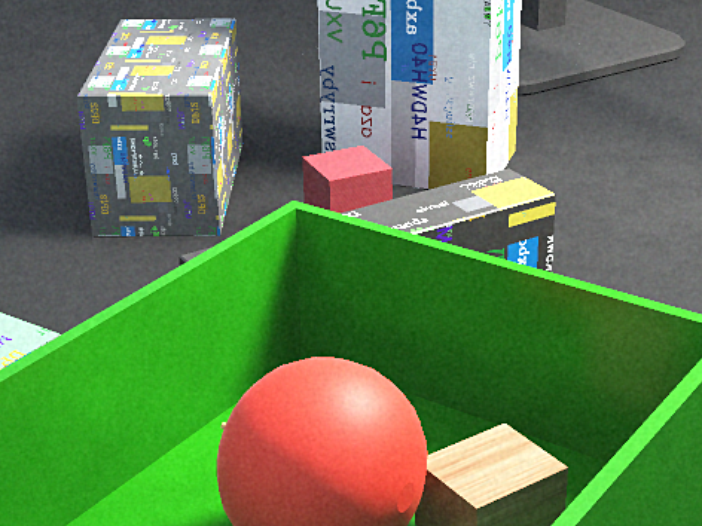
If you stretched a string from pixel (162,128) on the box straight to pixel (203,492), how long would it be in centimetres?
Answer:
~23.9 centimetres.
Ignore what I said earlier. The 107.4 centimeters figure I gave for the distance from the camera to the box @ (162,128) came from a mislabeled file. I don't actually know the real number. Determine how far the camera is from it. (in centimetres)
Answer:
~71.2 centimetres.
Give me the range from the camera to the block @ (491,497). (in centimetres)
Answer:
~48.1 centimetres.
